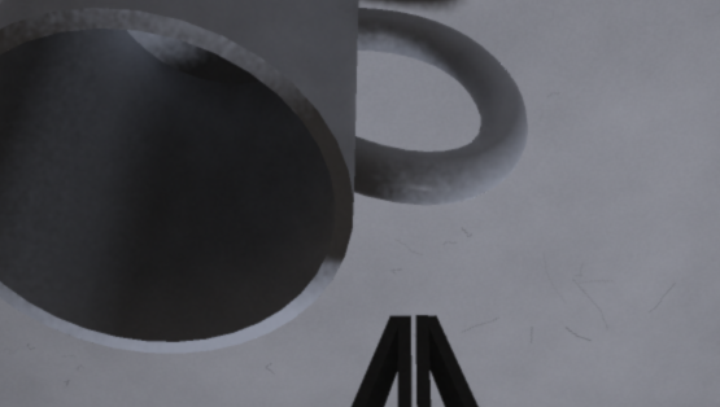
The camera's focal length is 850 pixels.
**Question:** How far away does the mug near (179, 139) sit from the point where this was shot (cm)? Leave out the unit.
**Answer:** 21.2

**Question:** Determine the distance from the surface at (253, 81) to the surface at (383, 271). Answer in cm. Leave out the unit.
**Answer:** 8.1

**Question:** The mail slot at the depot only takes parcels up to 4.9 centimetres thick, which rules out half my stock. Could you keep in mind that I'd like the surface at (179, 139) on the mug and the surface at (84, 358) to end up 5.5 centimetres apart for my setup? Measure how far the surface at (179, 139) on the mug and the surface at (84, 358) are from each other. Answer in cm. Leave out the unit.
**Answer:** 13.1

